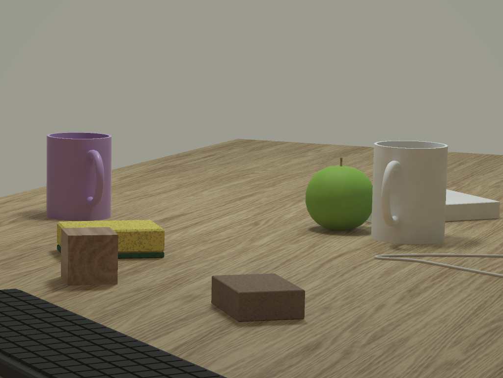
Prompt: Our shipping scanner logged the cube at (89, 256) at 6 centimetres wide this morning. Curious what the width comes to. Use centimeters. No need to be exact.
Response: 6 centimetres

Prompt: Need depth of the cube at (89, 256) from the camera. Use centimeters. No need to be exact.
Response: 183 centimetres

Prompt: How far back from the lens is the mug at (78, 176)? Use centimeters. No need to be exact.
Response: 226 centimetres

